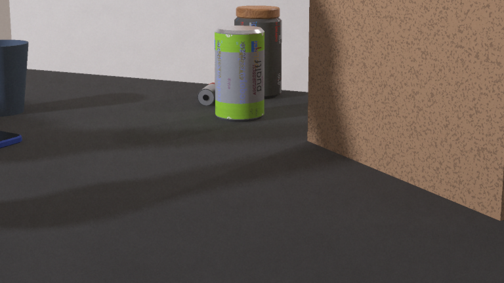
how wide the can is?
about 0.064 m
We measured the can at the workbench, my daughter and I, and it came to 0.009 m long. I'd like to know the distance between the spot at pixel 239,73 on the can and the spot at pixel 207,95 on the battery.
about 0.121 m
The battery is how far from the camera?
about 1.029 m
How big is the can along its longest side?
0.009 m can't be right. It looks like about 0.126 m.
